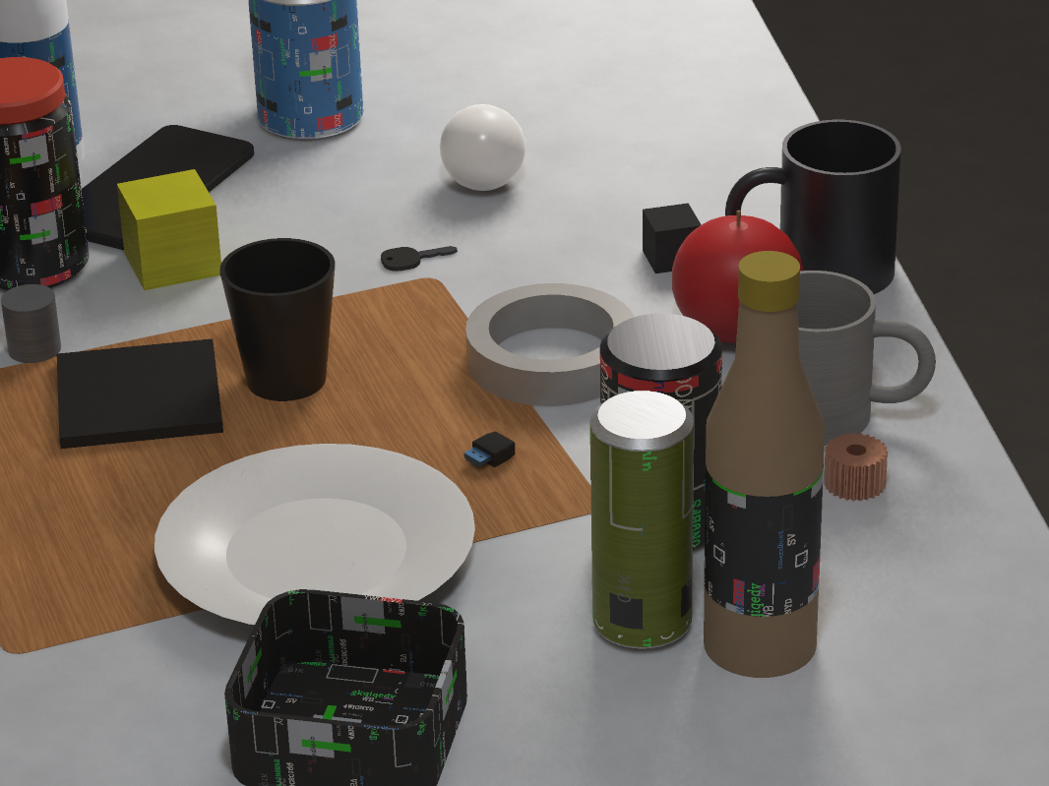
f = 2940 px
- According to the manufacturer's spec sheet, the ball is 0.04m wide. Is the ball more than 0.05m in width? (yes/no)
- No.
